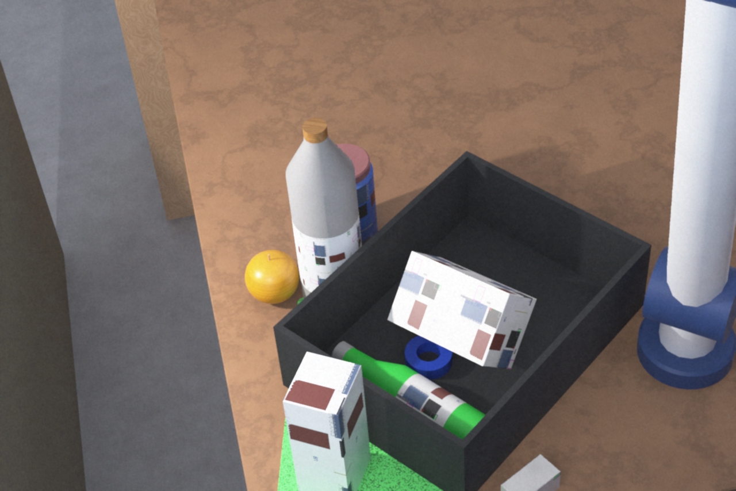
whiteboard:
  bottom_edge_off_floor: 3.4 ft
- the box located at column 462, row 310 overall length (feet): 0.6
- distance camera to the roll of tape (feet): 5.9
